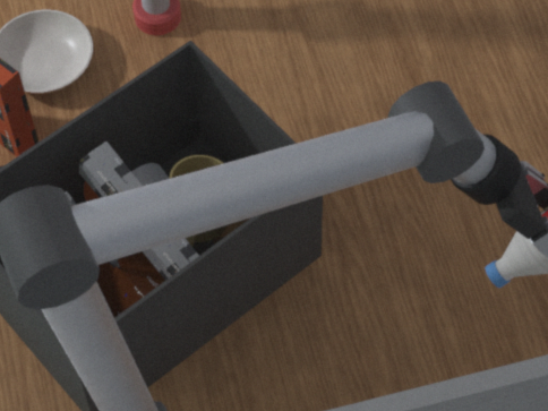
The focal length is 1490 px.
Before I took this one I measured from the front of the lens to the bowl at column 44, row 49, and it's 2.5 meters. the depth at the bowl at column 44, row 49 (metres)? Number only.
2.5
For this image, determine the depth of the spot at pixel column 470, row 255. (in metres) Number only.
2.29
